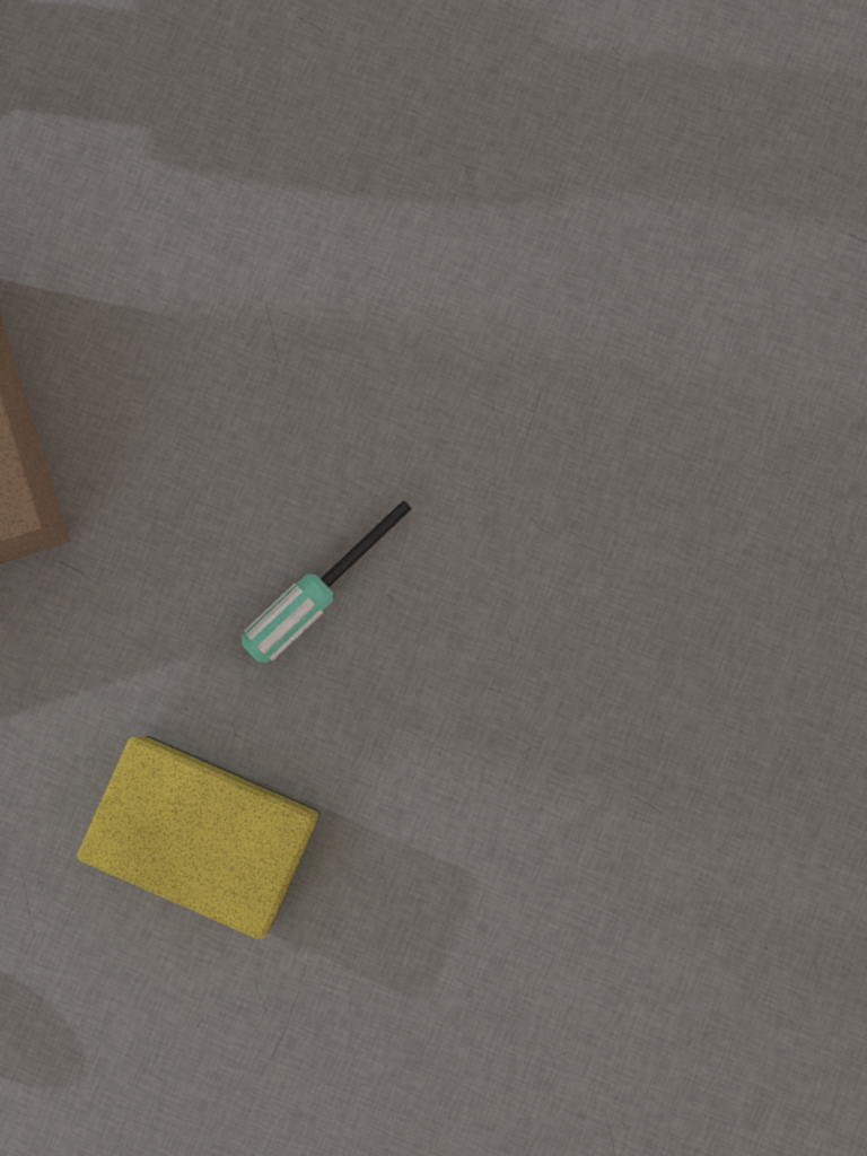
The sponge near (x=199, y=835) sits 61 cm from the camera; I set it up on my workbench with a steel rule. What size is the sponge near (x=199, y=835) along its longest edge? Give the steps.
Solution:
Depth = 61.0 cm (given)
Endpoints: (105, 793), (293, 876)
Apparent size = sqrt((293 - 105)**2 + (876 - 793)**2) = 206 px
Focal length ~ 1340 px
Physical size = depth * apparent size / focal length = 61.0 * 206 / 1340 = 9.4 cm
